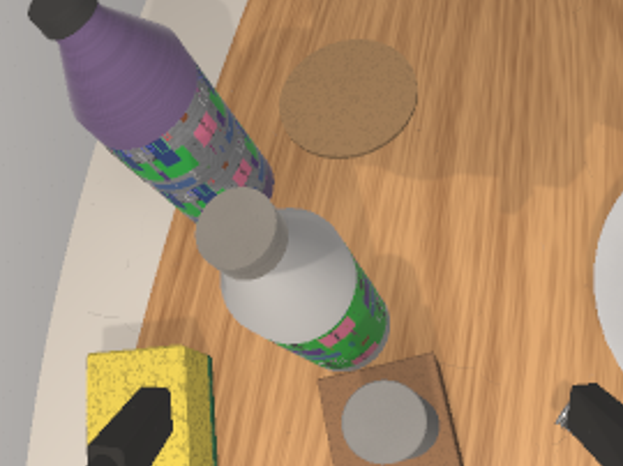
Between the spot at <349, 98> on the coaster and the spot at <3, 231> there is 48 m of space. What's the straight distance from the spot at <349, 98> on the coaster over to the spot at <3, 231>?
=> I think there's been a mix-up: it looks like 48.4 centimetres, not 48 m.
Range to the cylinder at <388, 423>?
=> 19.5 centimetres or so.
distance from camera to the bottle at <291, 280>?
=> The depth is 20.9 centimetres.
